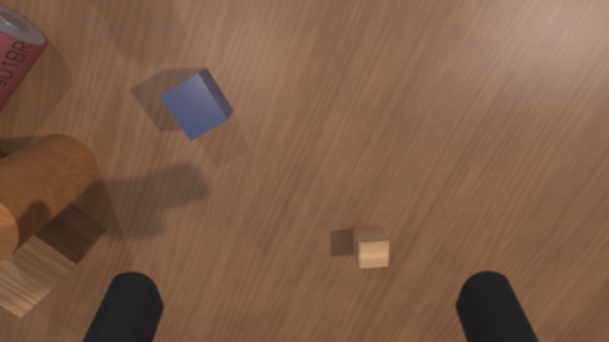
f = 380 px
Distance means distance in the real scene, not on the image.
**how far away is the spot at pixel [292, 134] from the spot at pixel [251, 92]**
Roughly 1.4 inches

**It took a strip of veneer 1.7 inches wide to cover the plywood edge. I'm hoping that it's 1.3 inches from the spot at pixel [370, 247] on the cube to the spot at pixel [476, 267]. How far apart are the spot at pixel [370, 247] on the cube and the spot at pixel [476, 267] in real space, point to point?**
Roughly 3.6 inches

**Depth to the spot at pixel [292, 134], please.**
Roughly 9.2 inches

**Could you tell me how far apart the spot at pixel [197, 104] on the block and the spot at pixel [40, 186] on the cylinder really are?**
Roughly 3.2 inches

